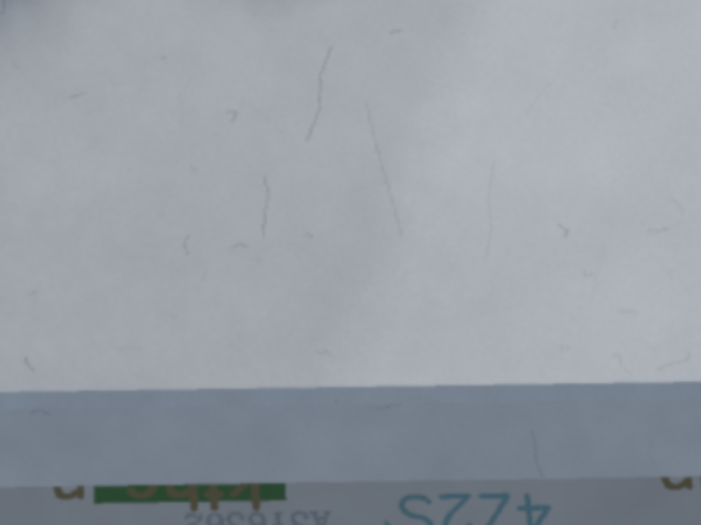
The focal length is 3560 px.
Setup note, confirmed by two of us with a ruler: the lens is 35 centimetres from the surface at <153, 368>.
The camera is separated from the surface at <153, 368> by 35 centimetres.
